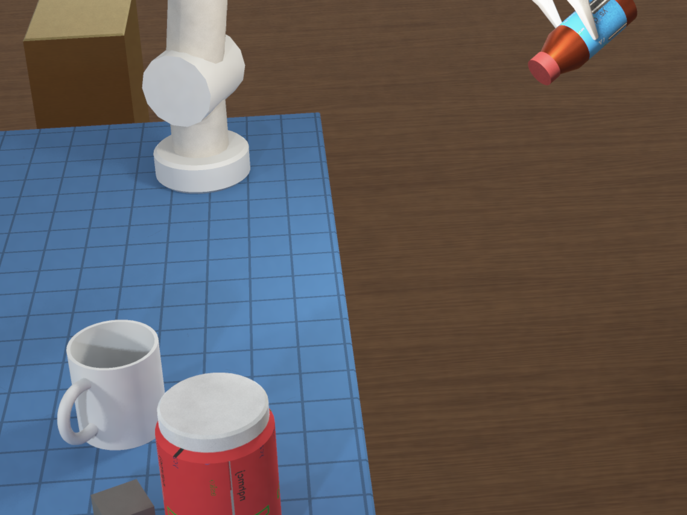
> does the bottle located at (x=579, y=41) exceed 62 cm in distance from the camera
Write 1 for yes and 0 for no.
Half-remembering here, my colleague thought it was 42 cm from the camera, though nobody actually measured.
1
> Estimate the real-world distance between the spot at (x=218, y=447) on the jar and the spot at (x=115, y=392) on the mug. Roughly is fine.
19 cm
